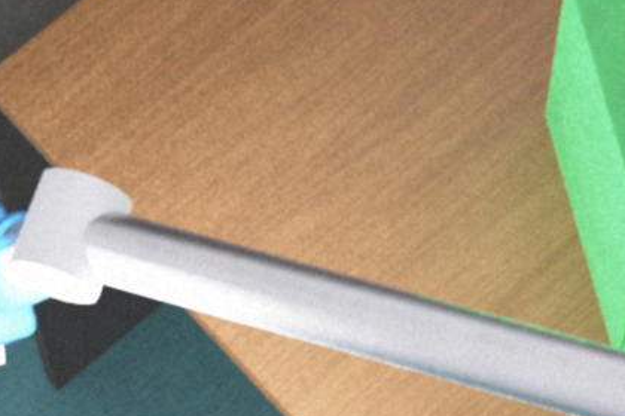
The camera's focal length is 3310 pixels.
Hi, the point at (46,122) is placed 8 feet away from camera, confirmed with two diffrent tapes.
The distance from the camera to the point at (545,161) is 8 feet.
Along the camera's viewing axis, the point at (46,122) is 8 feet out.
